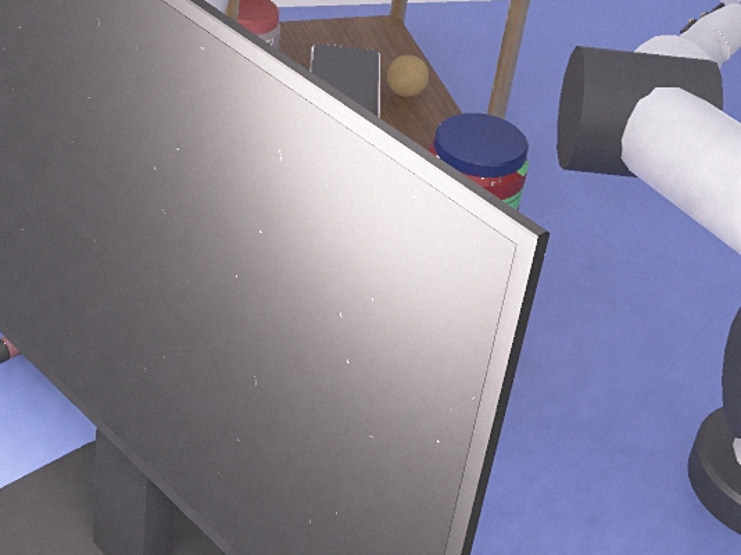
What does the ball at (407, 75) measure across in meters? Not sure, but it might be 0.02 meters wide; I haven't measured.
0.04 meters

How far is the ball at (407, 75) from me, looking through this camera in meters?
1.54 meters

